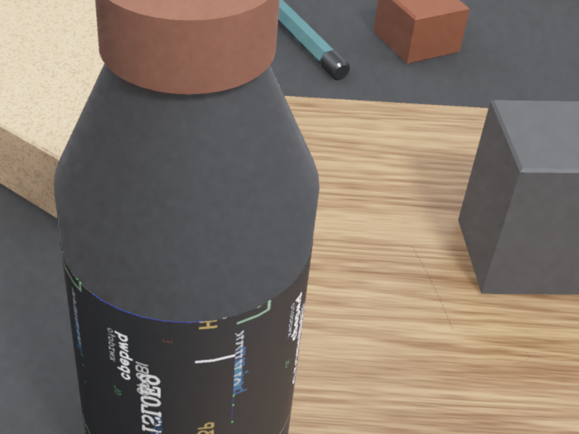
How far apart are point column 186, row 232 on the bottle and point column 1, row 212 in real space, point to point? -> Around 171mm, point to point.
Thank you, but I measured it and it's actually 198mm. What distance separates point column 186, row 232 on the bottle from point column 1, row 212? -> 198mm
